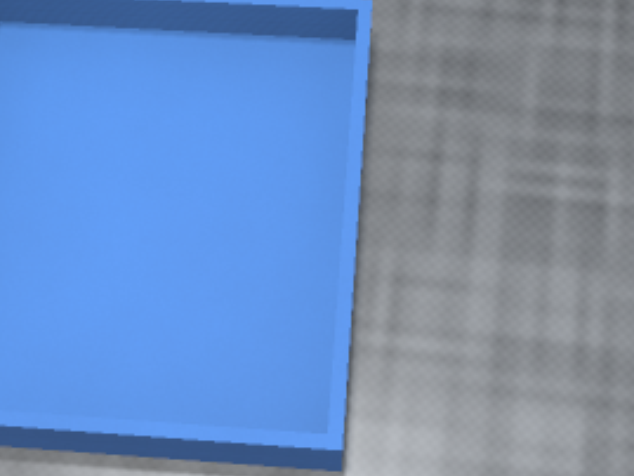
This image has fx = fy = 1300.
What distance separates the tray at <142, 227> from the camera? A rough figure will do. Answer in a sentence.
Along the camera's viewing axis, the tray at <142, 227> is 0.25 m out.
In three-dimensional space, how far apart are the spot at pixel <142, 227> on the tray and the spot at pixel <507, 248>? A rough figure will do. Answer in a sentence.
As the crow flies, the spot at pixel <142, 227> on the tray to the spot at pixel <507, 248> is 0.07 m.
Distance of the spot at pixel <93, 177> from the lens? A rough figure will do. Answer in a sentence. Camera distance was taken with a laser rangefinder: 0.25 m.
Along the camera's viewing axis, the spot at pixel <93, 177> is 0.25 m out.
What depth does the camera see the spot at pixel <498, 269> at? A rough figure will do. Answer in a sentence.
The spot at pixel <498, 269> has a depth from the camera of 0.24 m.
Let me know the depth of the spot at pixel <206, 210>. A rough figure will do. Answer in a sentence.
The spot at pixel <206, 210> is at a depth of 0.25 m.
